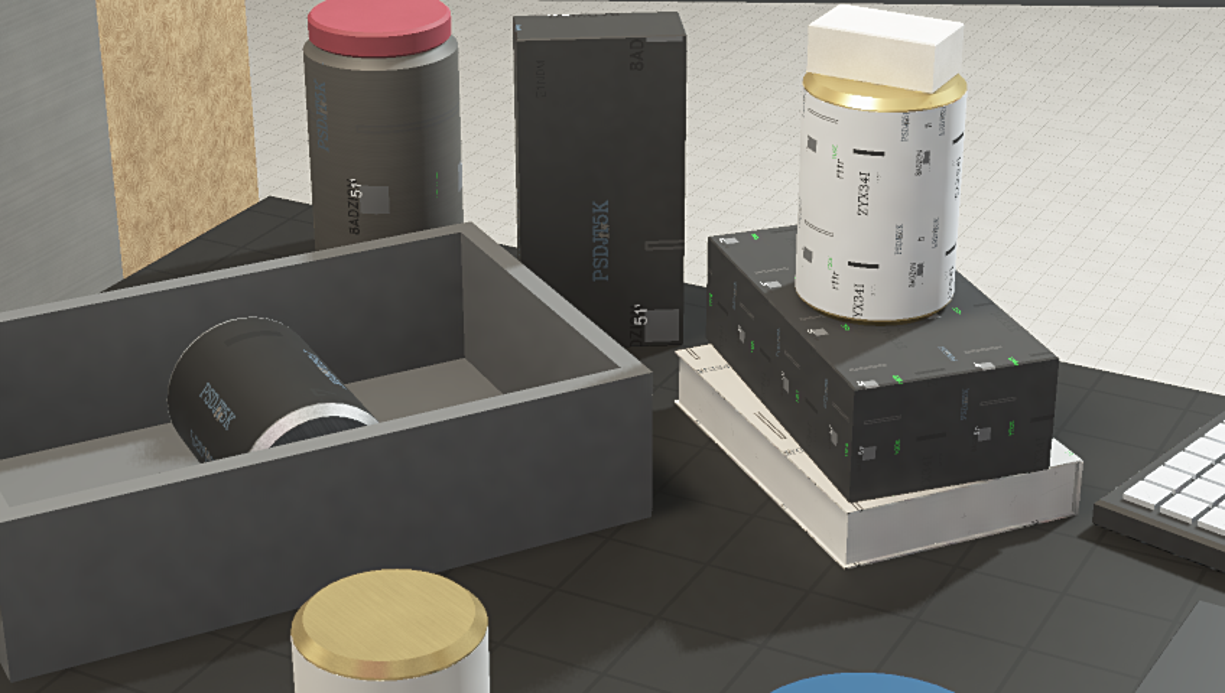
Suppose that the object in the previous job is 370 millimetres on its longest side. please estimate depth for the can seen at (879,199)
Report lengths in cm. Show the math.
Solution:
Actual size ≈ 11.1 cm
Opposite edges: (876, 325), (884, 87)
Size in pixels = √((884 − 876)² + (325 − 87)²) = 238 px
Focal length ≈ 2360 px
Depth = focal length × actual size ÷ size in pixels = 2360 × 11.1 ÷ 238 = 110.1 cm
